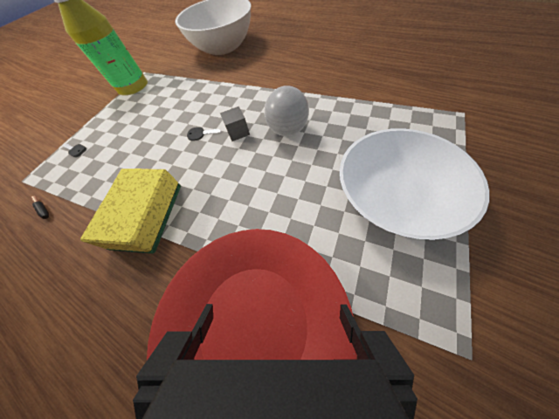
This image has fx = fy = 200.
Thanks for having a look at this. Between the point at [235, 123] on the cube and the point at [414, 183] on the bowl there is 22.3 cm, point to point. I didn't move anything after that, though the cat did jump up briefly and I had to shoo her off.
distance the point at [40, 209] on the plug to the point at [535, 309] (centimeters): 51.4
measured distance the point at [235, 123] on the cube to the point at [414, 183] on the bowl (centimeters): 22.3
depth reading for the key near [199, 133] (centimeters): 28.7
